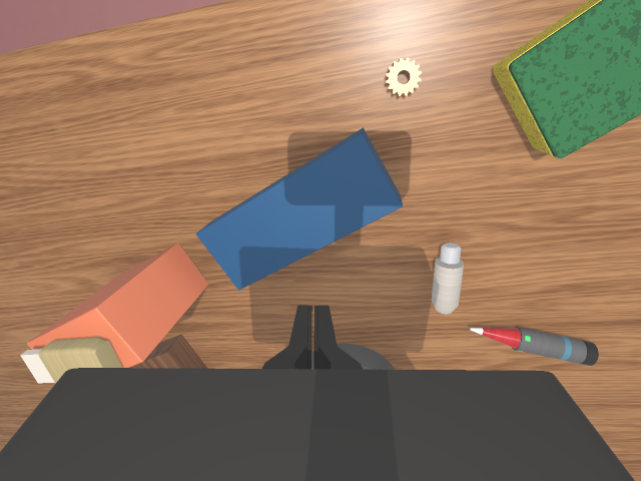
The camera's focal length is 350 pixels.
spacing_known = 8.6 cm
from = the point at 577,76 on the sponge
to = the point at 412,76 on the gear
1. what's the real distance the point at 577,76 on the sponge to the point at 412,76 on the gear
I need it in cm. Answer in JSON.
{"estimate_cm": 8.6}
